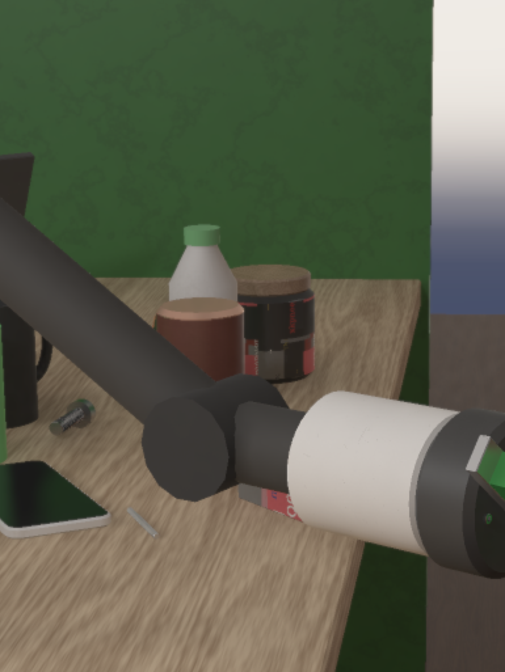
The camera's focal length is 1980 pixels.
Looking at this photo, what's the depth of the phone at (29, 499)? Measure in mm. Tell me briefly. The phone at (29, 499) has a depth from the camera of 1399 mm.
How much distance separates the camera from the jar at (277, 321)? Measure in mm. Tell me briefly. The jar at (277, 321) has a depth from the camera of 1740 mm.
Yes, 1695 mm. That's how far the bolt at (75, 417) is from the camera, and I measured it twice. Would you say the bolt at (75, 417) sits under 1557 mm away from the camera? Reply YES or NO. NO
